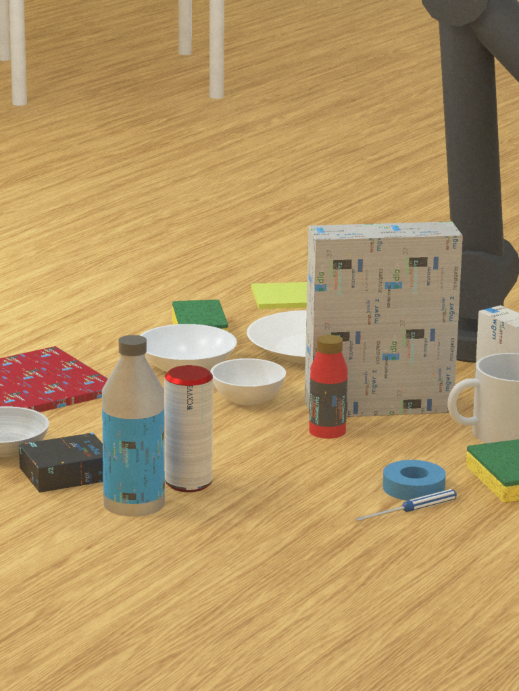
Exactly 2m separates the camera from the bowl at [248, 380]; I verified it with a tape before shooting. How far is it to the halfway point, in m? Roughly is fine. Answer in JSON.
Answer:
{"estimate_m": 1}
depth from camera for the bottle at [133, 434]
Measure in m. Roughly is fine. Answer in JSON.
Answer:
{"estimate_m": 1.7}
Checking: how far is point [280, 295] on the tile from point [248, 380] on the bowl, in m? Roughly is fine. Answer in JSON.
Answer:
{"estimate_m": 0.3}
